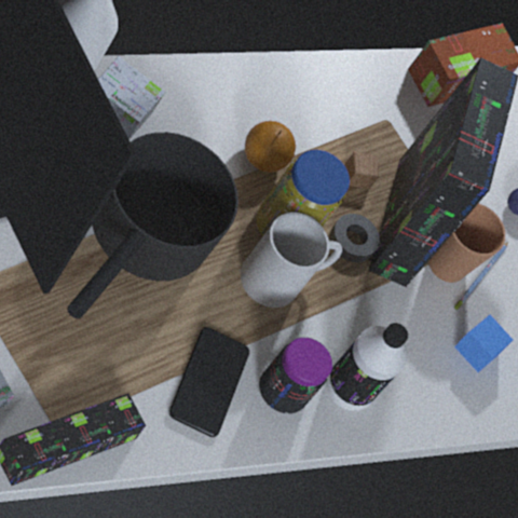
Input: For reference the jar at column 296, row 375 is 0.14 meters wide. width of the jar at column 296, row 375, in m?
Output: 0.14 meters wide.
